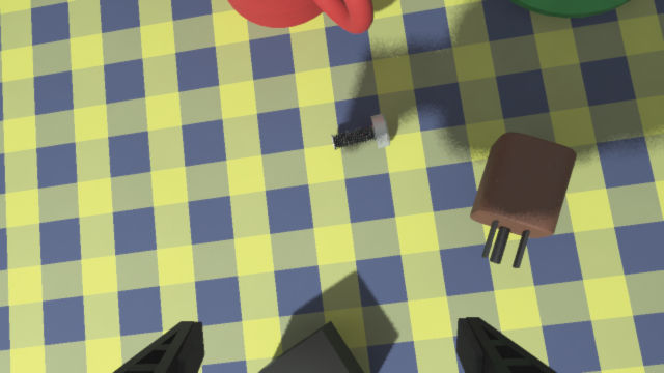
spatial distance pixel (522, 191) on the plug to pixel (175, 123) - 16.5 centimeters
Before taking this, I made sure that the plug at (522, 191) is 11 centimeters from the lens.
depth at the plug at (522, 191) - 11 centimeters
